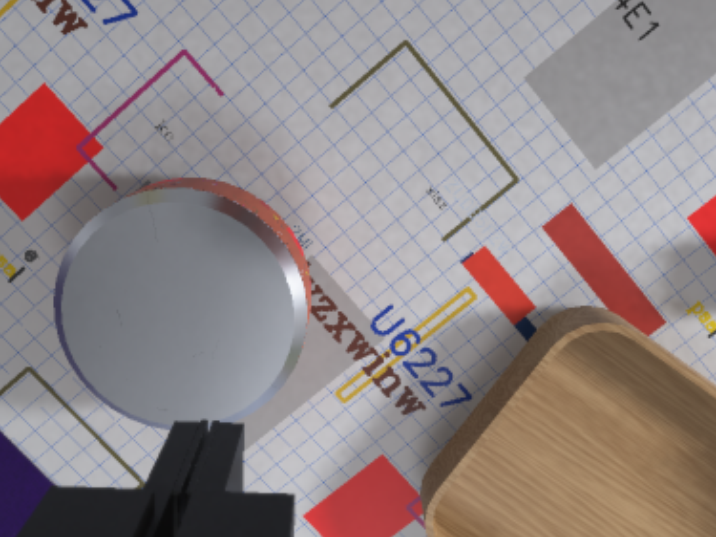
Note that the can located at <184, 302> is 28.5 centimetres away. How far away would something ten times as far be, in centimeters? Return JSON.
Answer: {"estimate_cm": 285}
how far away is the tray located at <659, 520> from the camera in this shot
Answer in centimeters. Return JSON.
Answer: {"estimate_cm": 34.7}
